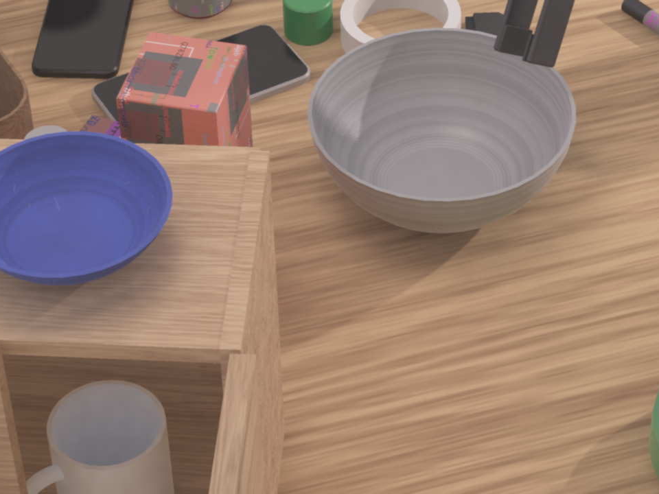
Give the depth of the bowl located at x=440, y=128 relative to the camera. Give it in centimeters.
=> 159.3
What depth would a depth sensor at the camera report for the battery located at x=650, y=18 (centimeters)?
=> 168
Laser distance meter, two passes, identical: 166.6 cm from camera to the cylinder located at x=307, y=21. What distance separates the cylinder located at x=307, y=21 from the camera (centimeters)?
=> 166.6
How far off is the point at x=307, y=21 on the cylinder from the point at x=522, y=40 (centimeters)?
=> 49.5
